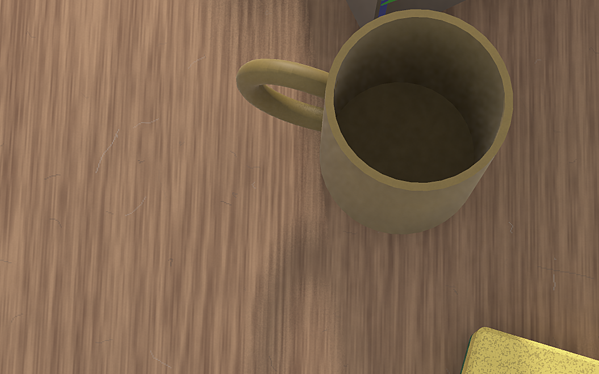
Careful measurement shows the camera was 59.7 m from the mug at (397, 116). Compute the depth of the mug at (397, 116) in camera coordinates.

Roughly 59.7cm. The 59.7 m figure must have the wrong number or unit.

